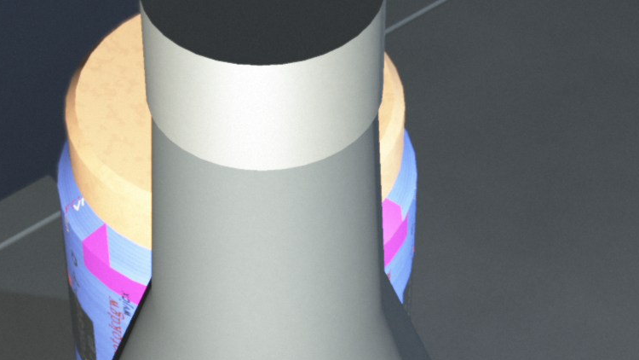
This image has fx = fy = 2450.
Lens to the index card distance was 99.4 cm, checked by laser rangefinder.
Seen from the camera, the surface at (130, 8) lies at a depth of 230 cm.
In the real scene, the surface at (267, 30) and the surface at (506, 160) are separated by 32.1 cm, point to point.
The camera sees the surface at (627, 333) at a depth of 56.7 cm.
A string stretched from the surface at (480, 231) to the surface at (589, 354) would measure 4.5 cm.
